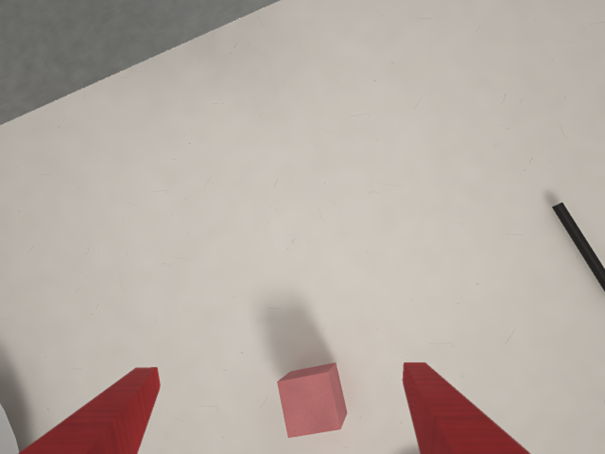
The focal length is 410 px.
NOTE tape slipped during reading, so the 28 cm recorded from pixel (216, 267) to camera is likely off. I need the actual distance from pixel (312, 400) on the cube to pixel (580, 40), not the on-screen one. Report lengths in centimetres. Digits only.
28

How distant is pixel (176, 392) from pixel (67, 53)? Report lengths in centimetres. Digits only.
143

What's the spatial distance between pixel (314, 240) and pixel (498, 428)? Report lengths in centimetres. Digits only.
19

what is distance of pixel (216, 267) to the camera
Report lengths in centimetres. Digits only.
29

